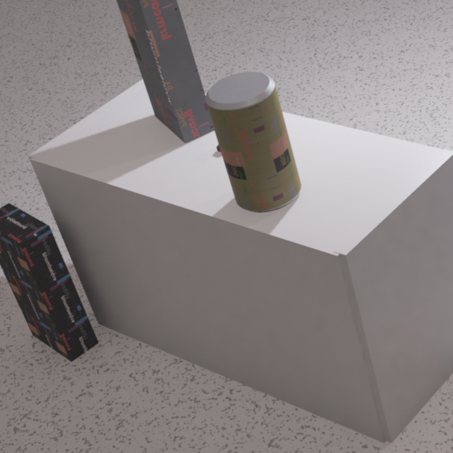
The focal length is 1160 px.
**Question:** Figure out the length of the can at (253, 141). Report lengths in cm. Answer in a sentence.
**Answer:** I'd put the can at (253, 141) at 13.3 centimetres.

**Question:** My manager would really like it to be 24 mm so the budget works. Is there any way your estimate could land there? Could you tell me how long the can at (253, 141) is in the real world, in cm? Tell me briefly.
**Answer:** 13.3 centimetres.

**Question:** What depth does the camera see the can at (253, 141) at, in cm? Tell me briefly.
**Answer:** 107.2 centimetres.

